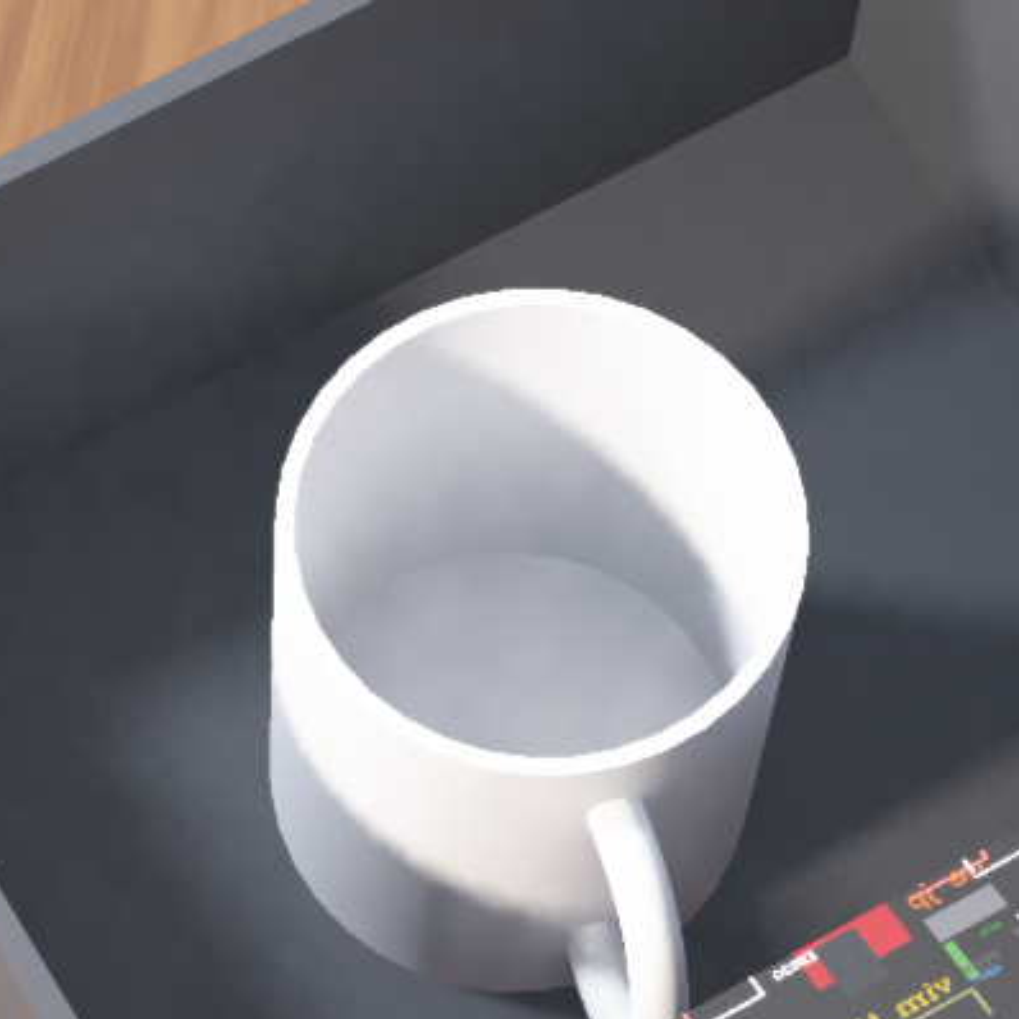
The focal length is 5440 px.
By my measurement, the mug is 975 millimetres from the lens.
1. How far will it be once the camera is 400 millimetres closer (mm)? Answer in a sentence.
Going by the figure you gave, it's 575 millimetres.
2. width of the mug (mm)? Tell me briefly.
83 millimetres
